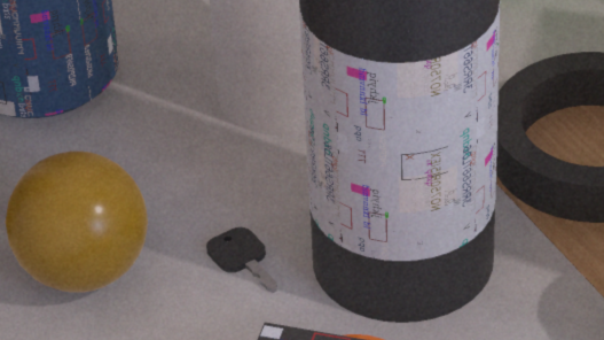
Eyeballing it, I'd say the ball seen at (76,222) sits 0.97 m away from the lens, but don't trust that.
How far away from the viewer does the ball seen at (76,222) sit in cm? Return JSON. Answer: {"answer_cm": 105.5}
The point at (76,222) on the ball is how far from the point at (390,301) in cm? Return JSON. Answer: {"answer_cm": 15}
